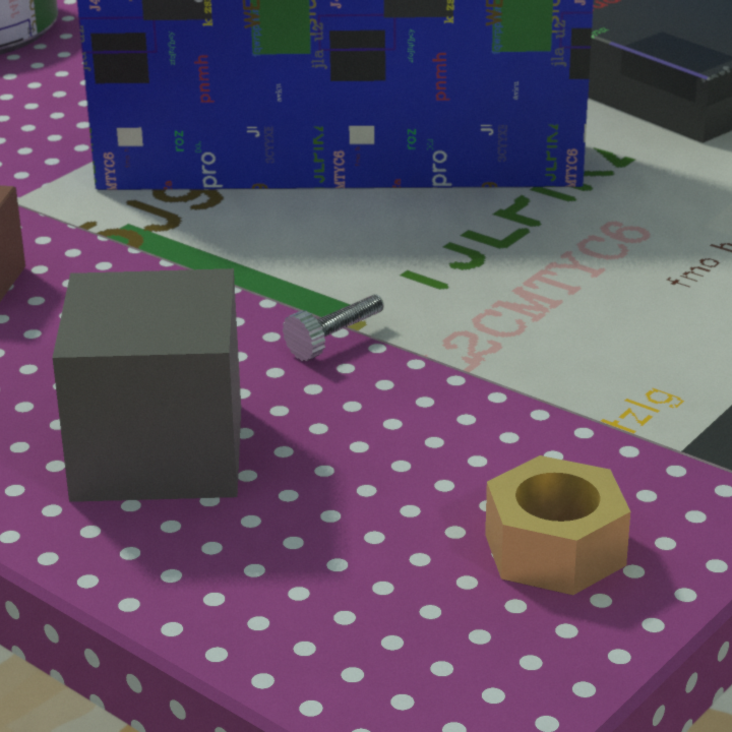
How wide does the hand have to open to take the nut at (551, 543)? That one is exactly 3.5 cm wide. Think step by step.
Real size = 3.5 cm (given)
Answer: 3.5 cm
